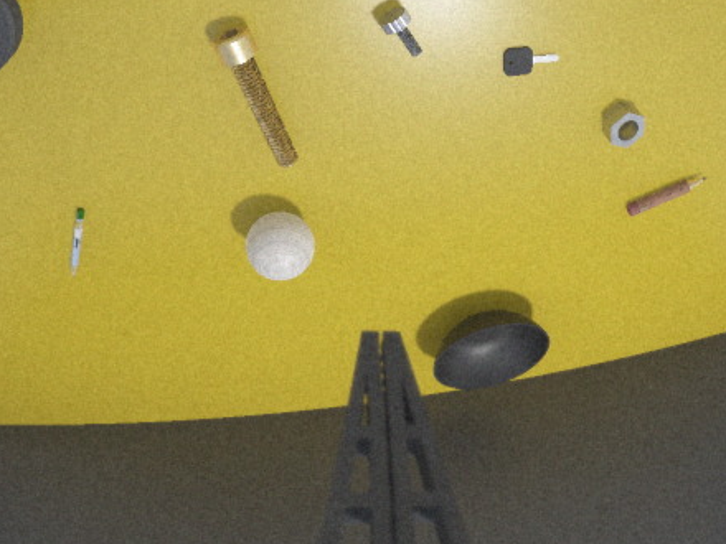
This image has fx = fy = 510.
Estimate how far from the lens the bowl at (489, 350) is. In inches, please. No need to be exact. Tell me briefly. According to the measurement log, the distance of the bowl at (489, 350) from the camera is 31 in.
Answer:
That's given as 31 in.
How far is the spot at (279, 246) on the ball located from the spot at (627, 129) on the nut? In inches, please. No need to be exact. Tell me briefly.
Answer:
Straight line: 15 in.
